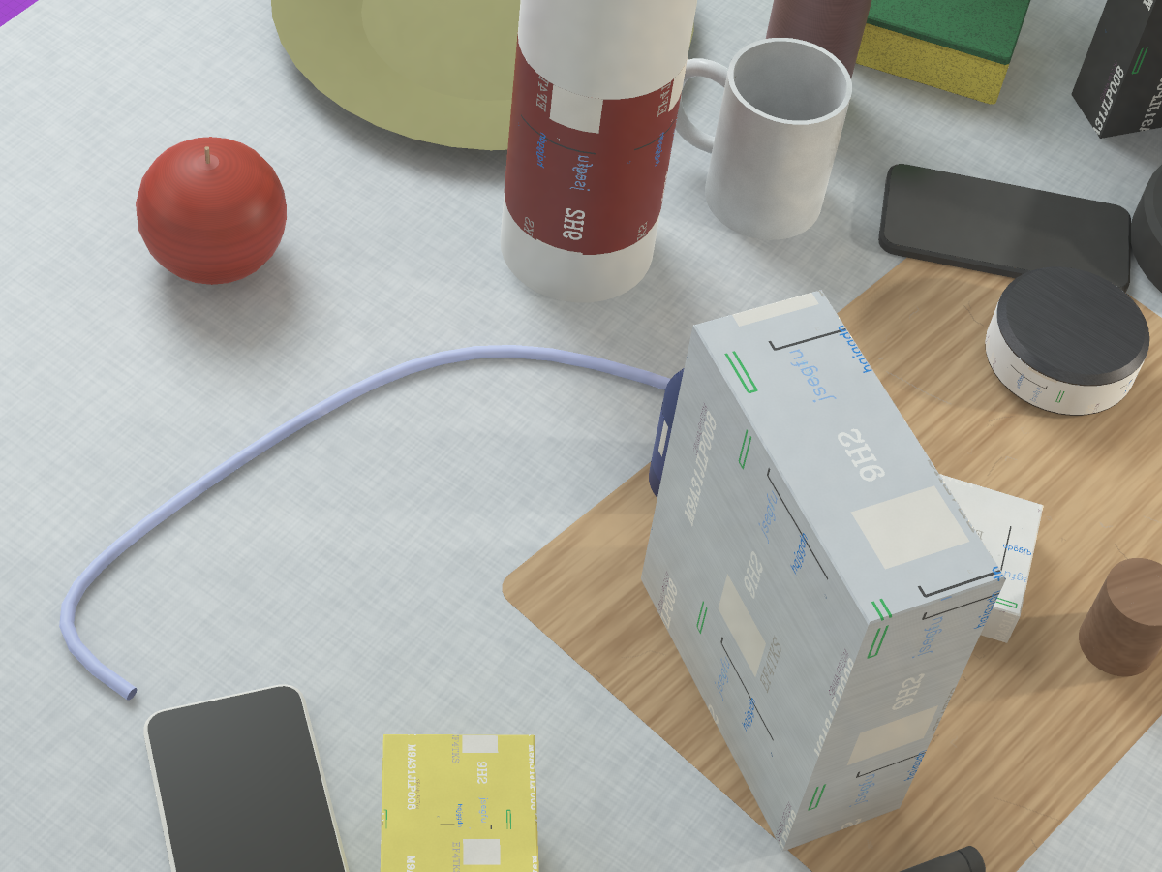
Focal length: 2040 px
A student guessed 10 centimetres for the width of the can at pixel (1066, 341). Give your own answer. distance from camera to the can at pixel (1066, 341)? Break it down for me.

True span: about 8.3 cm
Edge pixels: (995, 312), (1139, 370)
Span in the image = sqrt((1139 - 995)^2 + (370 - 312)^2) = 155 px
Distance from the camera = focal length * true span / span in the image = 2040 * 8.3 / 155 = 109.2 cm
